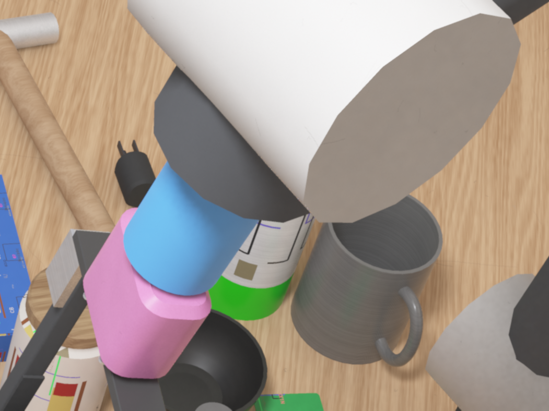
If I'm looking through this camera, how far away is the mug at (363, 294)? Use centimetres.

150.1 cm

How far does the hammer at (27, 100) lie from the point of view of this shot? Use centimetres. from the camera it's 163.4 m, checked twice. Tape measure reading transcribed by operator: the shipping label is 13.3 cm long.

It looks closer to 163.4 cm, so I'd double-check that 163.4 m.

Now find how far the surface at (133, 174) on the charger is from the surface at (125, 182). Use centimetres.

1 cm

